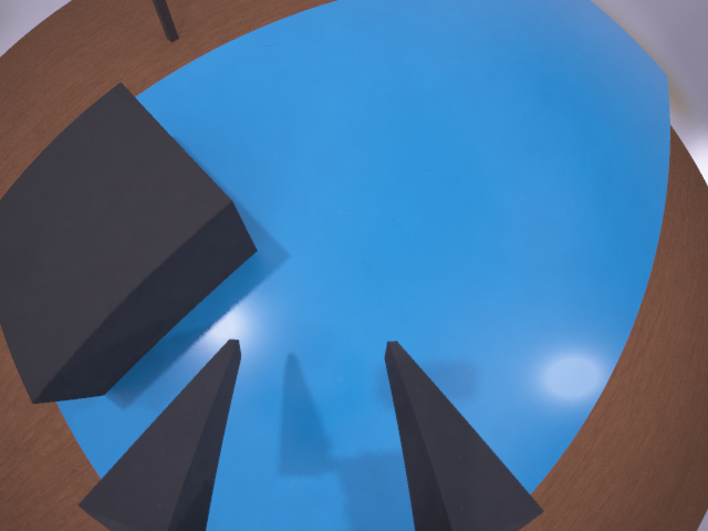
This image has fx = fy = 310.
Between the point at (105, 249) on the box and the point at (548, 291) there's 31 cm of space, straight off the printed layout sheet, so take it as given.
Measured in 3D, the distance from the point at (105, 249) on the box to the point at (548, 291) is 31 cm.
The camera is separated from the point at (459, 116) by 27 cm.
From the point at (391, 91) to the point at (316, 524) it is 36 cm.
